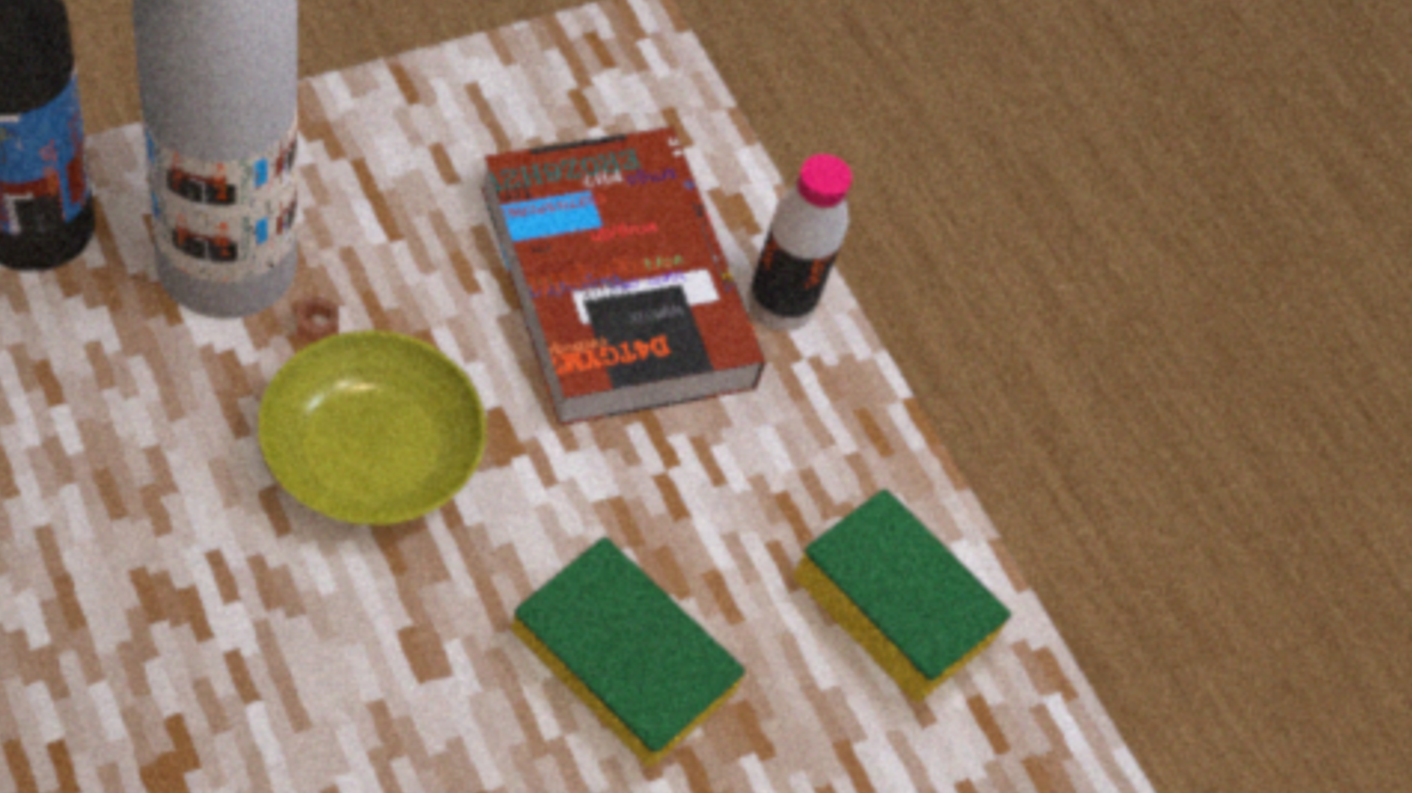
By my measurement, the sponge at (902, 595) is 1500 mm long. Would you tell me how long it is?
1500 mm can't be right. It looks like about 107 mm.

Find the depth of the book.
1277 mm.

